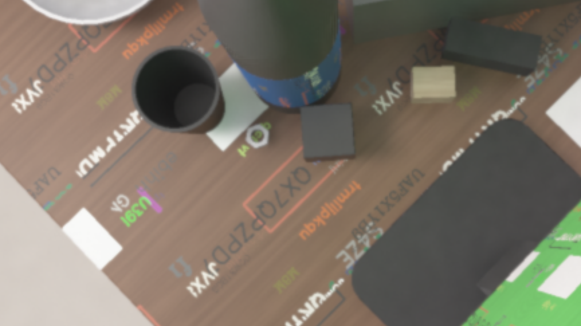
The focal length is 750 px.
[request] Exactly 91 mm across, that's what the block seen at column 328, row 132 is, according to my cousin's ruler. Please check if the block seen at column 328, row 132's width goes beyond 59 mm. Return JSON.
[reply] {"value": true}
